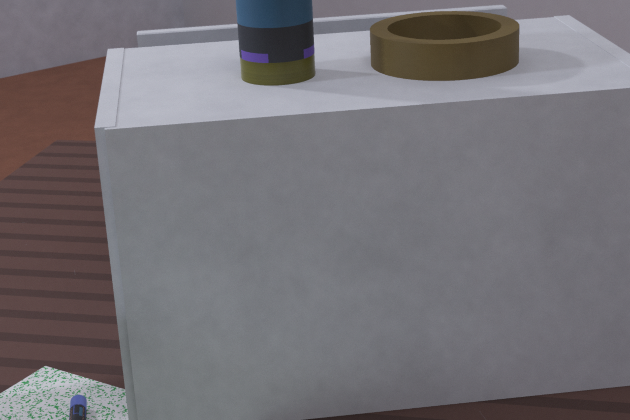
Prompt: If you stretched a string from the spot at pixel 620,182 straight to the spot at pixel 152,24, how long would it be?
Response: approx. 403.8 cm

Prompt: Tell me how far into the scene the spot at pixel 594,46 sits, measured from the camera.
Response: approx. 83.5 cm

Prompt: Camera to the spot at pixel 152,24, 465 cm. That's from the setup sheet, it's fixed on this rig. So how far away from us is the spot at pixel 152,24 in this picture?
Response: 465 cm

